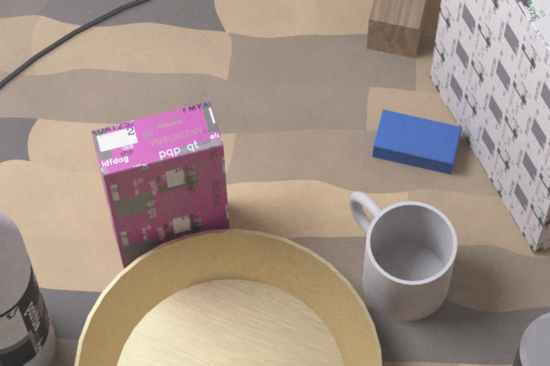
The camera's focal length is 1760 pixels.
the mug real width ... 0.07 metres.
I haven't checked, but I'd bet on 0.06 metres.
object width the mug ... 0.07 metres.
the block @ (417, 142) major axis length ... 0.07 metres.
